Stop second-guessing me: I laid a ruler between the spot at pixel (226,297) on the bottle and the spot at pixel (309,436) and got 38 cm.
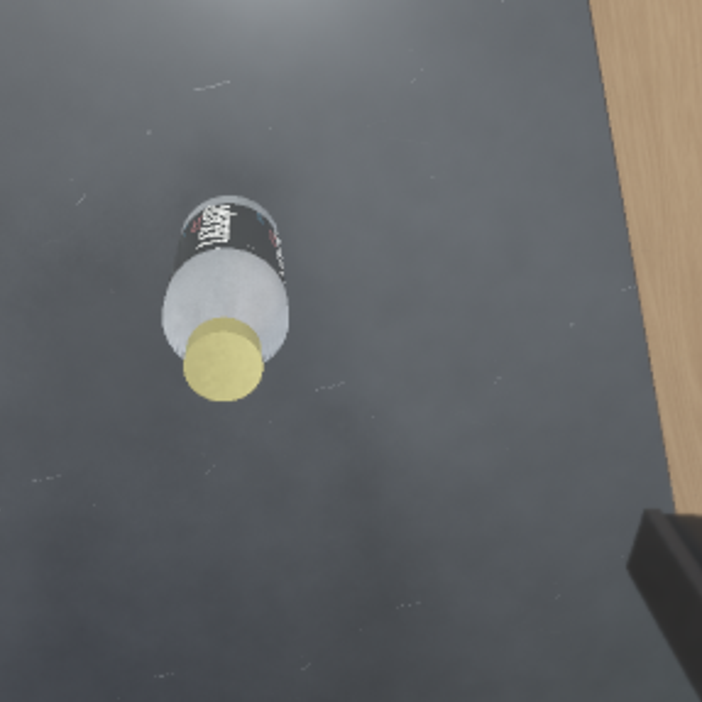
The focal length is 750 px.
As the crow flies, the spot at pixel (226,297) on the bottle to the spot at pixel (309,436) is 38 cm.
